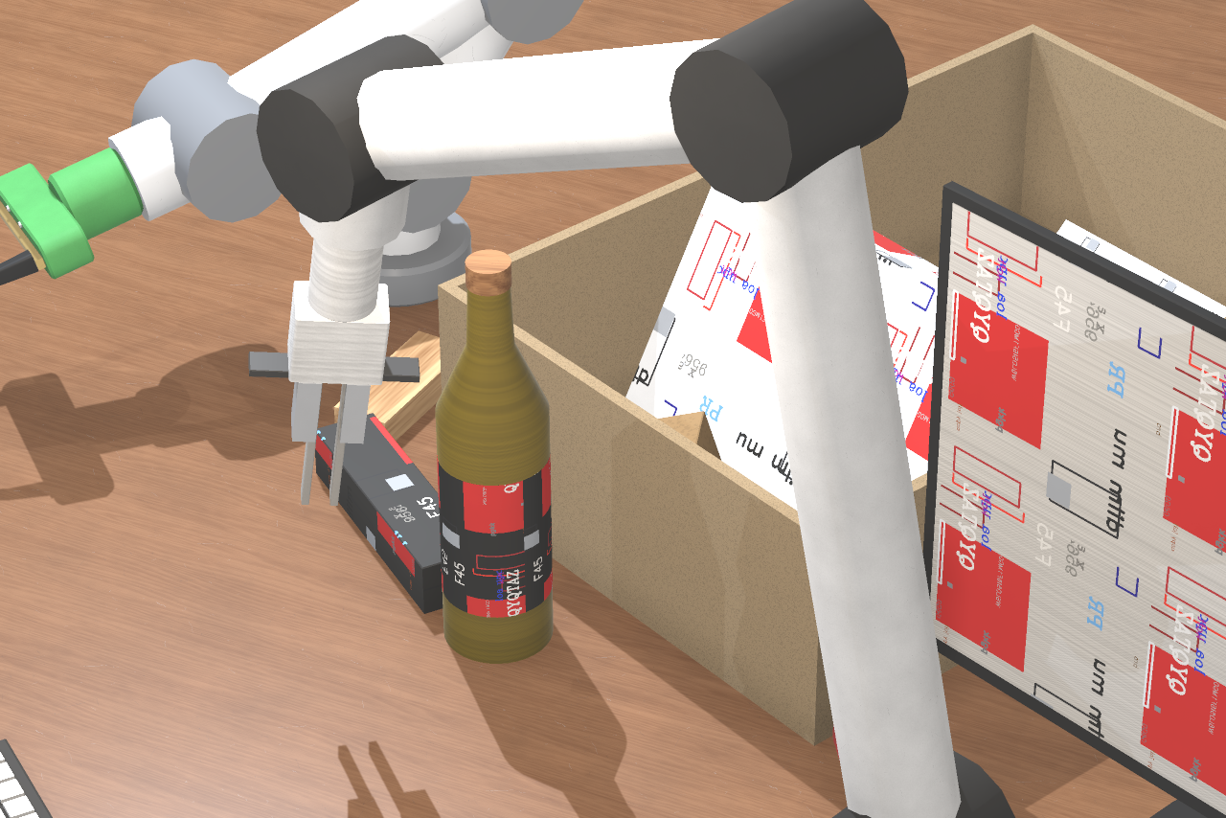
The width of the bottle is 0.08 meters.
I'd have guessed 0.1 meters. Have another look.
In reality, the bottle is 0.08 meters wide.
